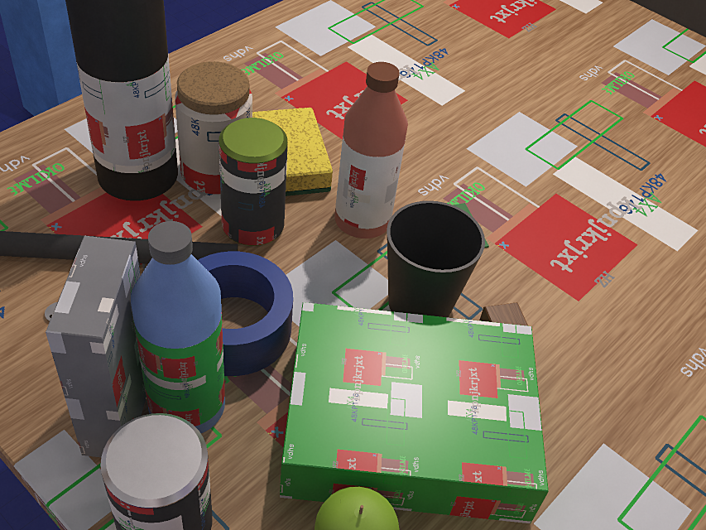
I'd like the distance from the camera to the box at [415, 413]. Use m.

0.696 metres

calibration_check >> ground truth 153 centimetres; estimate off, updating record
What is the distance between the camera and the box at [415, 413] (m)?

1.53 metres

